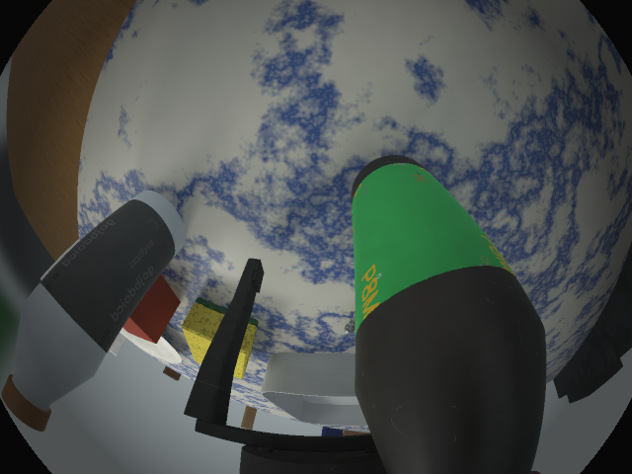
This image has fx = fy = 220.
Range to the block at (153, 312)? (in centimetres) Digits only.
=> 16.2
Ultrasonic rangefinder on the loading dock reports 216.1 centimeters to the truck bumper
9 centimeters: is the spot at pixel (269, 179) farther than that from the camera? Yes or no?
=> Yes
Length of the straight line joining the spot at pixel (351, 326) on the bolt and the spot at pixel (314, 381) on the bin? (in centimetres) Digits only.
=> 8.5
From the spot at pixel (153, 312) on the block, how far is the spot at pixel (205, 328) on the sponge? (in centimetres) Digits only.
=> 5.8
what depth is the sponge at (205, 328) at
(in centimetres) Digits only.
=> 16.9
